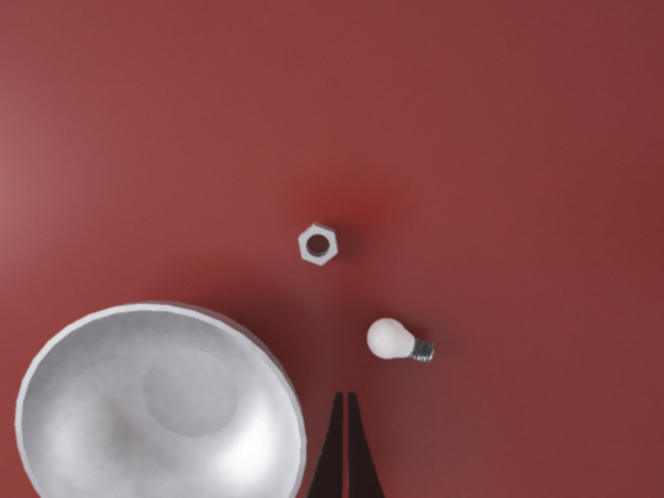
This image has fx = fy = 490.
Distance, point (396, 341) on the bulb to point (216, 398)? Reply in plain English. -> My estimate is 11.4 centimeters.
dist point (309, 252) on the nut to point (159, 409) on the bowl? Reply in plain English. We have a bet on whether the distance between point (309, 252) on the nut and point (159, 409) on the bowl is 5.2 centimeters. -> approx 13.4 centimeters
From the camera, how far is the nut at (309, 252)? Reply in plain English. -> 26.4 centimeters from the camera.
